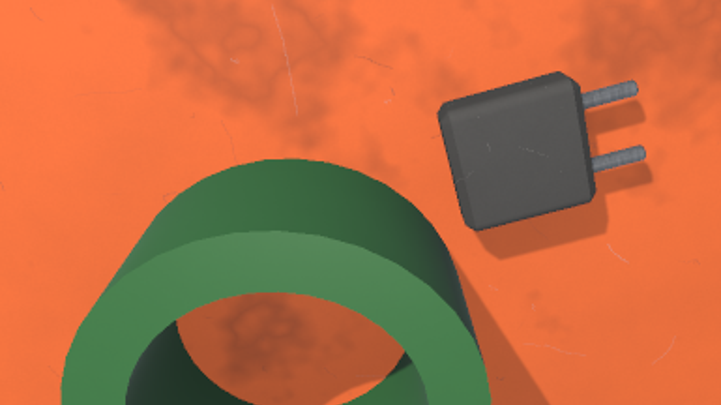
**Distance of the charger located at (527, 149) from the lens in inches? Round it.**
Somewhere near 7 inches.

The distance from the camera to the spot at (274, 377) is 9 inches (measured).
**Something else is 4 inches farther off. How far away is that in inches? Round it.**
That comes to 13 inches.

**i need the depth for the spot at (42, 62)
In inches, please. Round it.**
That's 7 inches.

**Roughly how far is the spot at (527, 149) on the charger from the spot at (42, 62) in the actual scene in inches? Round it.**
It comes to 6 inches.

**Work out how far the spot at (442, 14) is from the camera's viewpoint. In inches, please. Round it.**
The camera is 7 inches from the spot at (442, 14).

